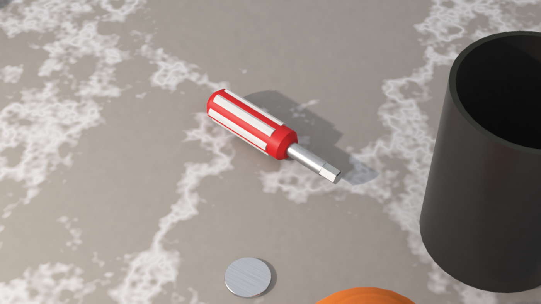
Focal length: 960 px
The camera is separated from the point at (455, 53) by 59.5 centimeters.
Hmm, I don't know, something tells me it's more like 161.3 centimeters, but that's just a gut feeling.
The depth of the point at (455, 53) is 59.5 centimeters.
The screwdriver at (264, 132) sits 52.6 centimeters from the camera.
